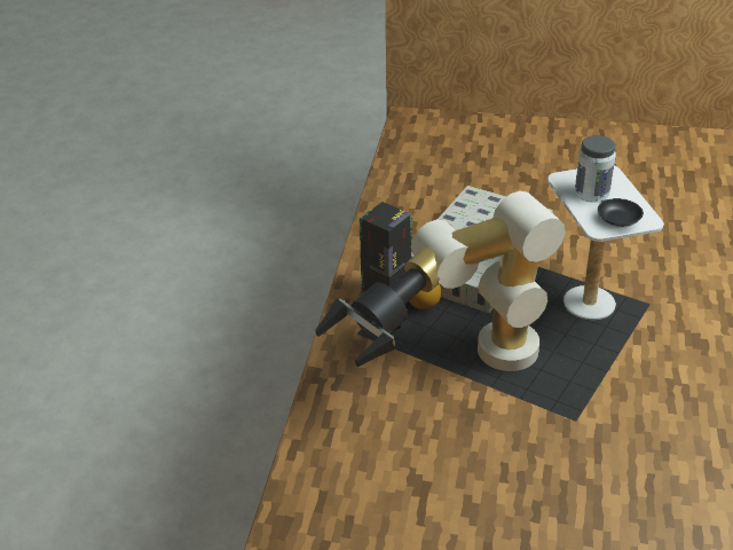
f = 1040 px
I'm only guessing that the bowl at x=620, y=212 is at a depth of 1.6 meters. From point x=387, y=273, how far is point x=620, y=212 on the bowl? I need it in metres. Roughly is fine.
0.4 meters.
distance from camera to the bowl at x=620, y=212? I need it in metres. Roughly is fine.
1.9 meters.
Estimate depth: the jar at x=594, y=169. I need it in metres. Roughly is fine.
1.8 meters.
